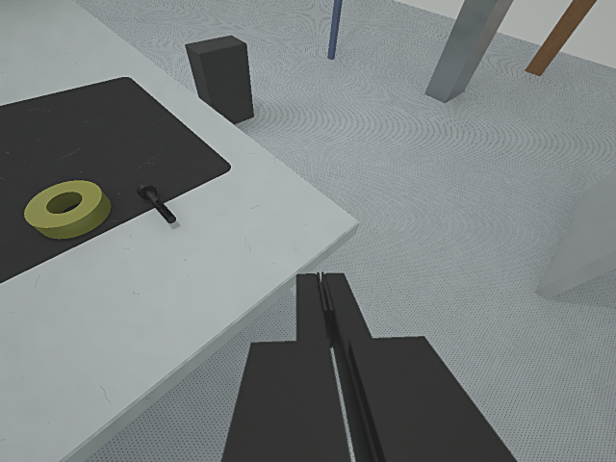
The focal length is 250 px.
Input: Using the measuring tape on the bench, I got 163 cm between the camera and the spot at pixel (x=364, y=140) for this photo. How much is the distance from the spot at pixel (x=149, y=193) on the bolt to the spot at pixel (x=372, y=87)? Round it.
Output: 225 cm
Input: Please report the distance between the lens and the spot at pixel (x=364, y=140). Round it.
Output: 163 cm
